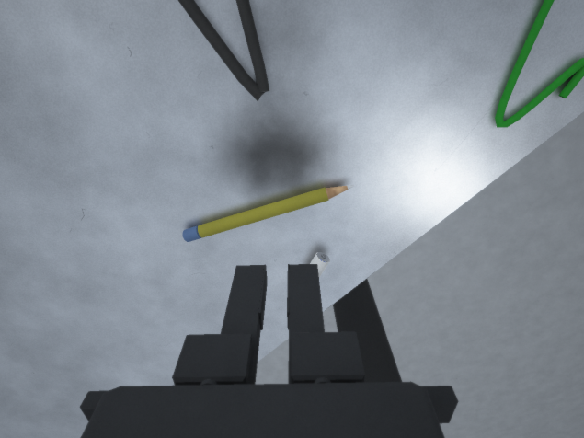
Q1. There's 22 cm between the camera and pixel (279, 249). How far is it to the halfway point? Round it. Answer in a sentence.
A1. Going by the figure you gave, it's 11 cm.

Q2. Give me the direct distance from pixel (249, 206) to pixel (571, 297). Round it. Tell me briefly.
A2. Straight line: 177 cm.

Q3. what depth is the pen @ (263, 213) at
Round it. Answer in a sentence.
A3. It's 20 cm away.

